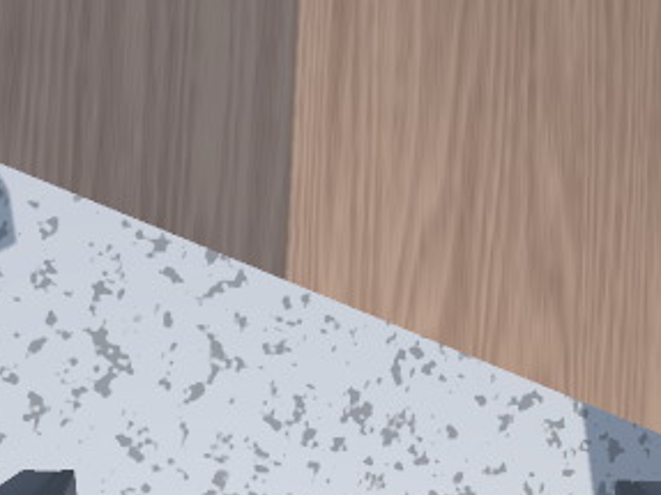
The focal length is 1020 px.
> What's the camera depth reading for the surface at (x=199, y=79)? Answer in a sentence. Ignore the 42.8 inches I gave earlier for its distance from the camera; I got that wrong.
Seen from the camera, the surface at (x=199, y=79) lies at a depth of 45 inches.
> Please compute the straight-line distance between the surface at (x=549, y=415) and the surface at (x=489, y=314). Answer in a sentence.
A straight line from the surface at (x=549, y=415) to the surface at (x=489, y=314) would be 41.8 inches long.
